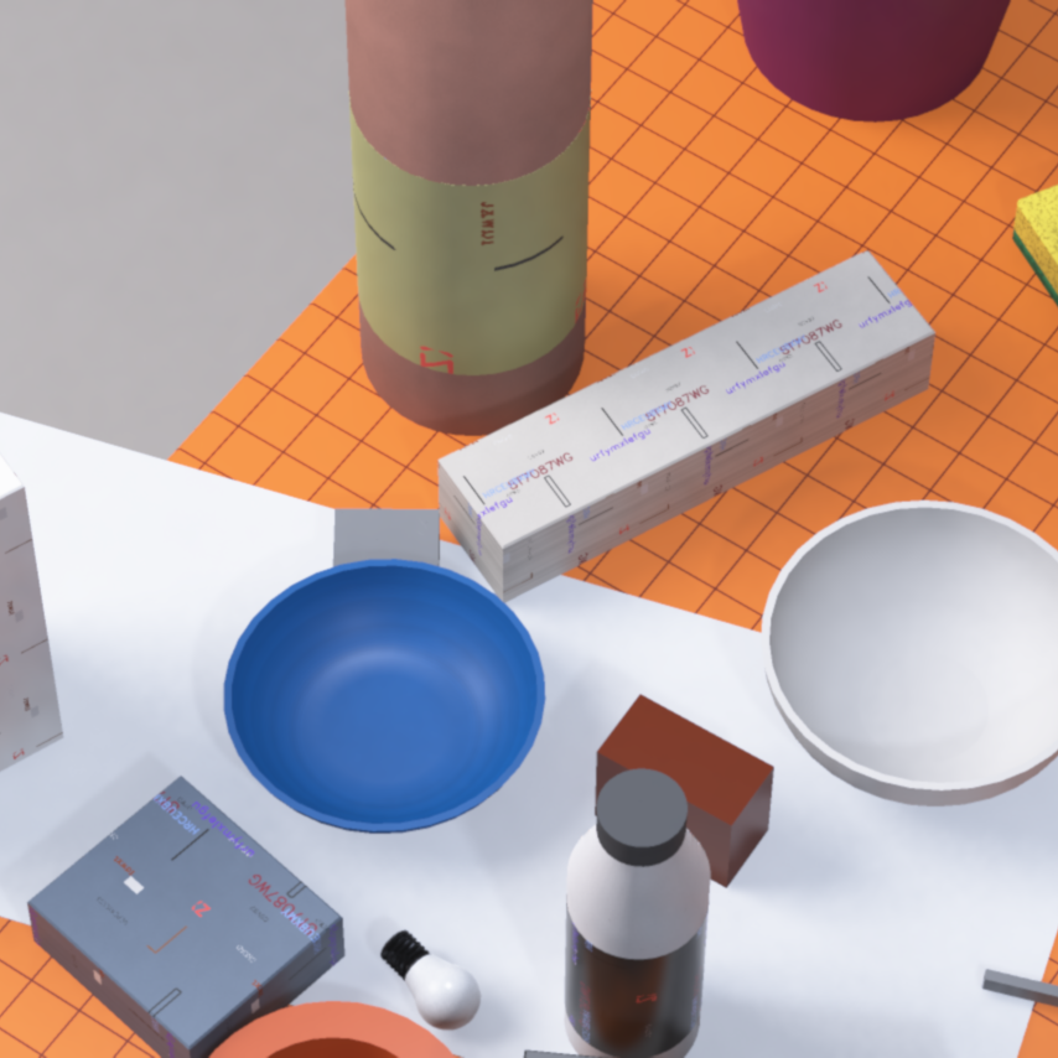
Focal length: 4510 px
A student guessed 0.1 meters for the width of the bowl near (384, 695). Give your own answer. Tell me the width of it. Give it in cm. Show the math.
Distance from the camera ≈ 164.8 cm
Edges: (223, 696), (544, 696)
Span in the image = 544 − 223 = 321 px
Real span = distance from the camera × span in the image ÷ focal length = 164.8 × 321 ÷ 4510 = 11.7 cm
